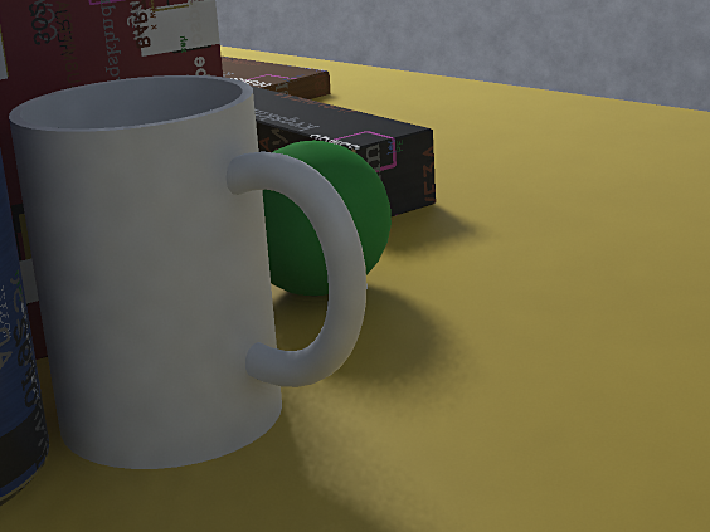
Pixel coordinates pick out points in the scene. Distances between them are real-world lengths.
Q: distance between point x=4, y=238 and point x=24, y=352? 3 cm
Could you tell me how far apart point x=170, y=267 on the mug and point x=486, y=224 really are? 22 cm
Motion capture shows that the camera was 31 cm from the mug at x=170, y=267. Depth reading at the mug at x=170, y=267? 31 cm
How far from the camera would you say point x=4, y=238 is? 30 cm
